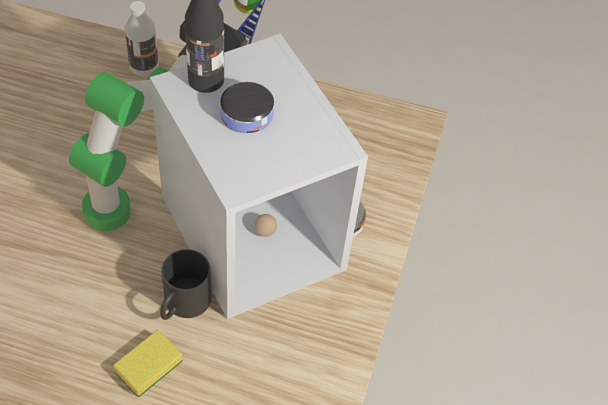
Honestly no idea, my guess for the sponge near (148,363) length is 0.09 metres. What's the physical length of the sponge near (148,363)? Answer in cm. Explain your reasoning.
Distance from the camera ≈ 157.9 cm
Opposite edges: (124, 382), (171, 343)
Apparent size = sqrt((171 - 124)^2 + (382 - 343)^2) = 61 px
Focal length ≈ 940 px
Actual size = distance from the camera * apparent size / focal length = 157.9 * 61 / 940 = 10.2 cm
